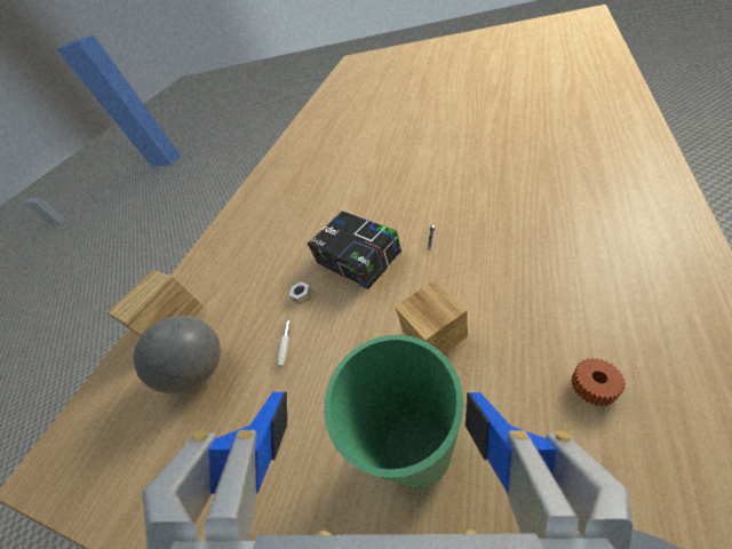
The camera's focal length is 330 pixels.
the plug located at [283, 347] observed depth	30 cm.
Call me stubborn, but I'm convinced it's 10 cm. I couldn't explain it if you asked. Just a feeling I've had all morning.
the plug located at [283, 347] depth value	30 cm.
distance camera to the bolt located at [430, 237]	35 cm.
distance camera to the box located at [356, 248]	33 cm.
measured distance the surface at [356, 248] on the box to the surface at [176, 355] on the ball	18 cm.
